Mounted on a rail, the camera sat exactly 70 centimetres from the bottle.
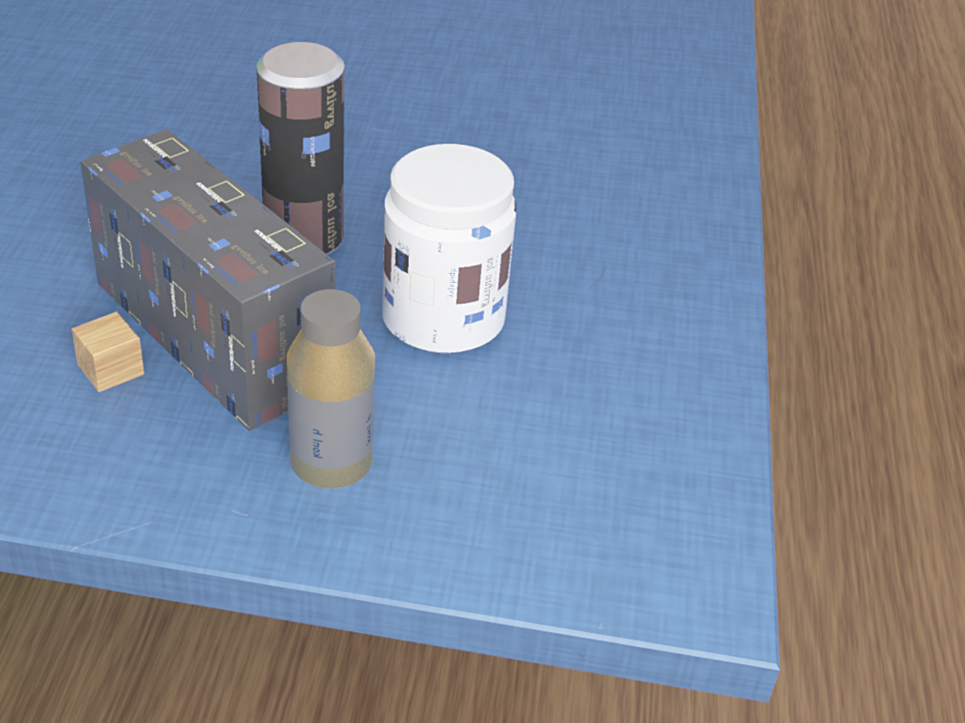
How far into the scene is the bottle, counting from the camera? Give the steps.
Depth = 70.0 cm (given)
No estimate is needed, so the answer is 70.0 cm.
